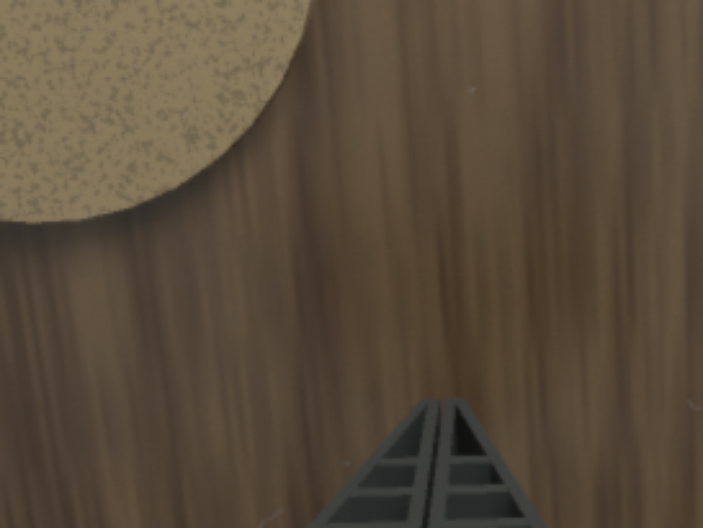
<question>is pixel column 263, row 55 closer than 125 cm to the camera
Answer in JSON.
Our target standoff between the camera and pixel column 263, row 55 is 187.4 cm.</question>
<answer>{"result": true}</answer>
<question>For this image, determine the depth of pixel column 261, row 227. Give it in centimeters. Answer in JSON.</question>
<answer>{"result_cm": 16.8}</answer>
